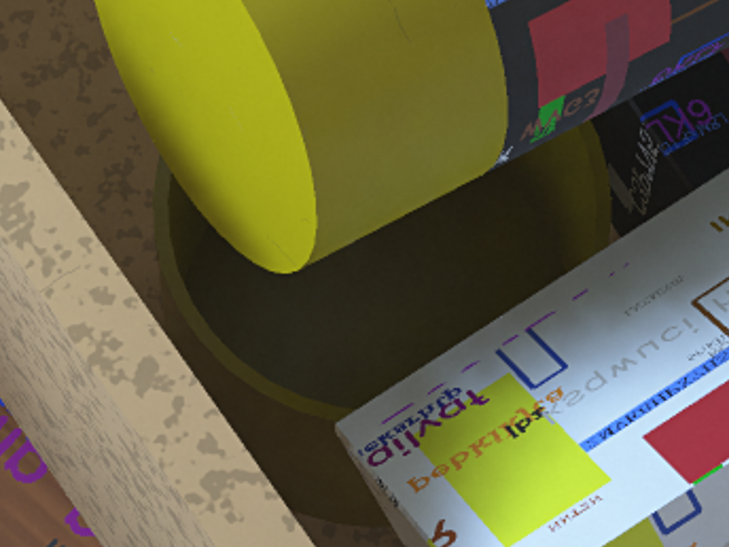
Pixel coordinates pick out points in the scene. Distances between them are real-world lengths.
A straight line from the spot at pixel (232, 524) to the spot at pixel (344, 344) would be 18.4 cm long.
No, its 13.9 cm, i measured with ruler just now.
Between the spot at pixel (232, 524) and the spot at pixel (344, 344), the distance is 13.9 cm.
